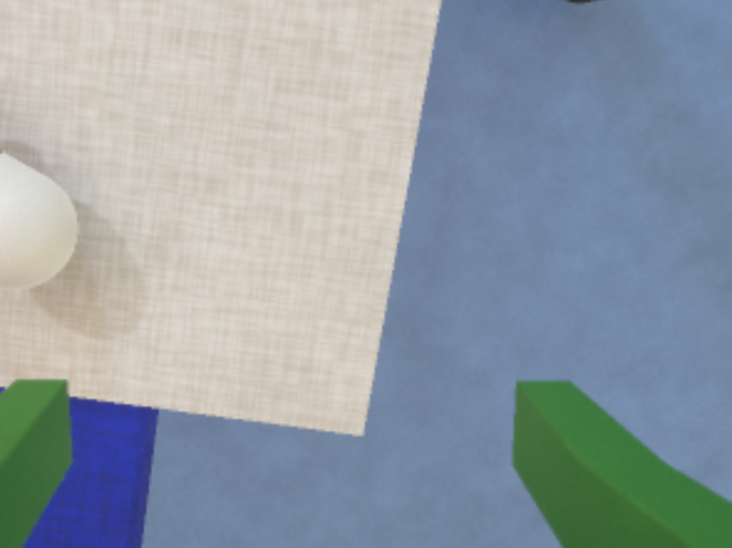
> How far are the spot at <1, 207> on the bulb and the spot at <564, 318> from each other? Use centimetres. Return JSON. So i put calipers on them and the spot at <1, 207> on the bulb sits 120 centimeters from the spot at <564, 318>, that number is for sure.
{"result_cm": 120}
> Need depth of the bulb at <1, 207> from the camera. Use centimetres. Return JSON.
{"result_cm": 17.2}
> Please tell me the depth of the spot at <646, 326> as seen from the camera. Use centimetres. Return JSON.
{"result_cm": 131.4}
